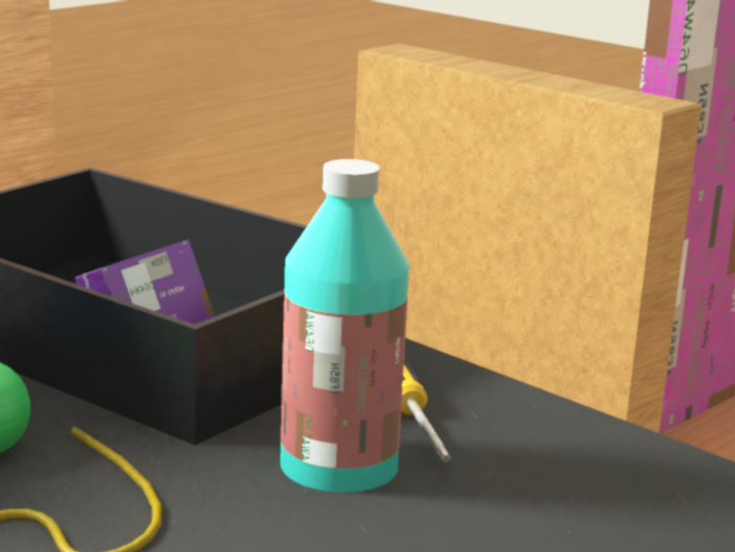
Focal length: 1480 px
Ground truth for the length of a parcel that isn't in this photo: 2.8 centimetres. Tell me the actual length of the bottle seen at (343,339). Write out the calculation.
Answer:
Depth ≈ 81.9 cm
Endpoints: (336, 491), (352, 160)
Span in the image = √((352 - 336)² + (491 - 160)²) = 331 px
Physical span = depth × span in the image / focal length = 81.9 × 331 / 1480 = 18.3 cm
